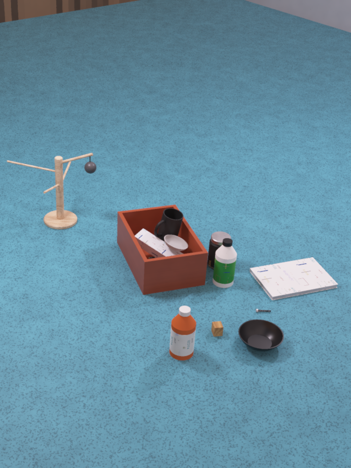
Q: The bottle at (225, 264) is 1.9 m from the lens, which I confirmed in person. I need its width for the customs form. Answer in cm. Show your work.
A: Distance from the camera ~ 190.0 cm (from the question)
Edges: (215, 261), (235, 264)
Size in the image = sqrt((235 - 215)**2 + (264 - 261)**2) = 20 px
Focal length ~ 710 px
Physical size = distance from the camera * size in the image / focal length = 190.0 * 20 / 710 = 5.4 cm
